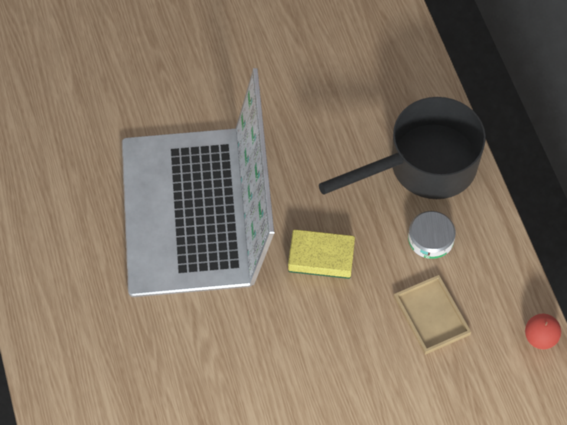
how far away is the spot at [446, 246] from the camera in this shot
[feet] The spot at [446, 246] is at a depth of 7.9 ft.
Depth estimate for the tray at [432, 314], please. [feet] Relative to the camera, the tray at [432, 314] sits at a depth of 7.8 ft.
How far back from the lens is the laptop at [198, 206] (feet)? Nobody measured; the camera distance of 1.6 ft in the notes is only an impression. The depth at the laptop at [198, 206] is 8.1 ft.
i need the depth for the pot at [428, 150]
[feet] The pot at [428, 150] sits 8.3 ft from the camera.
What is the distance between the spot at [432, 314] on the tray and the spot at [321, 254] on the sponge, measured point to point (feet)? The spot at [432, 314] on the tray and the spot at [321, 254] on the sponge are 0.7 ft apart.
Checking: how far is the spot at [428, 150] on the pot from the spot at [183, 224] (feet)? The spot at [428, 150] on the pot and the spot at [183, 224] are 1.6 ft apart.
